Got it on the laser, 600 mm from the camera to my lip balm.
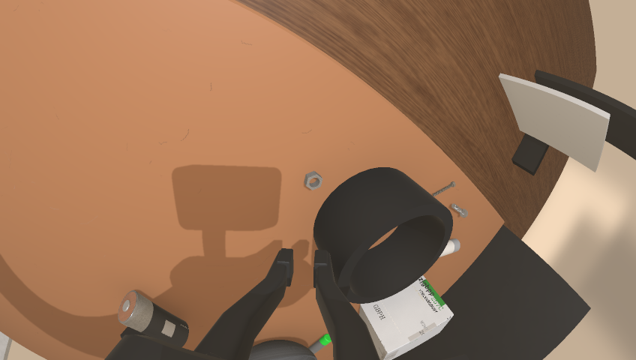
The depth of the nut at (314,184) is 146 mm.
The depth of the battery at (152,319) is 133 mm.
